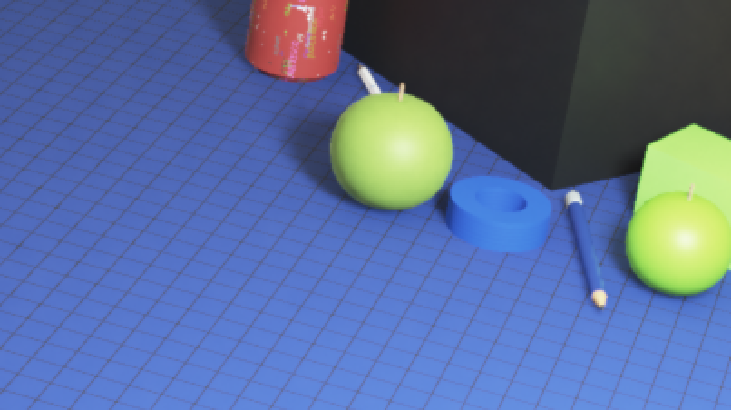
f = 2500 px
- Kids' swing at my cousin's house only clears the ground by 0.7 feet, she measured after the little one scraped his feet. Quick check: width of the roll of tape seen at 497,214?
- 0.2 feet
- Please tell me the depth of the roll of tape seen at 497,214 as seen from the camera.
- 4.9 feet
